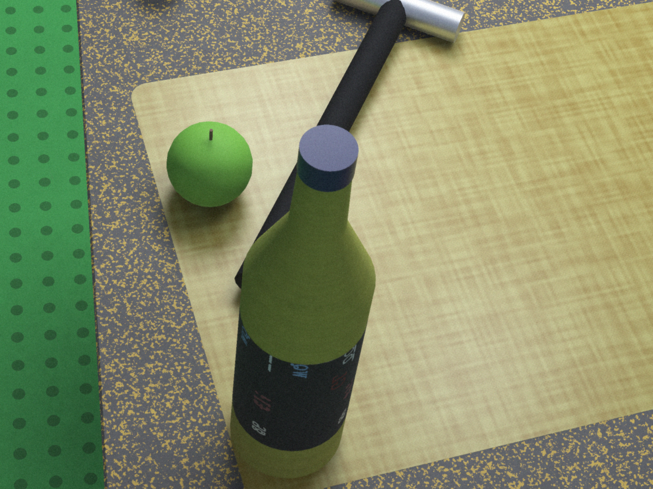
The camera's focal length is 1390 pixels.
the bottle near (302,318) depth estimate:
76.3 cm.
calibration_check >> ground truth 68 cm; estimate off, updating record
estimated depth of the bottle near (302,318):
68 cm.
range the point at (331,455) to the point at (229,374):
8.3 cm.
